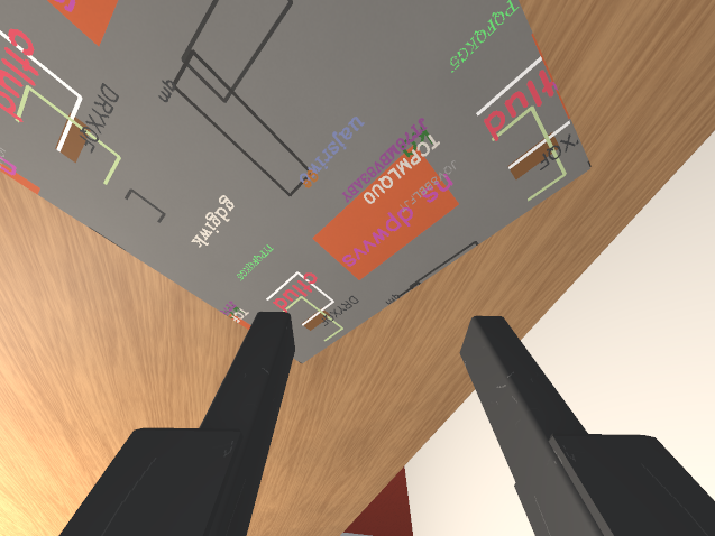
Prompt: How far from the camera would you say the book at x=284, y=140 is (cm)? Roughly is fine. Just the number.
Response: 9

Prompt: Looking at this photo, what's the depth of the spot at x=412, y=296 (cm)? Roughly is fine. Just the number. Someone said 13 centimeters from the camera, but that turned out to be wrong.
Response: 14

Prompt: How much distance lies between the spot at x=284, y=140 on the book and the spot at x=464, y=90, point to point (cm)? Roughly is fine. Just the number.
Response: 6

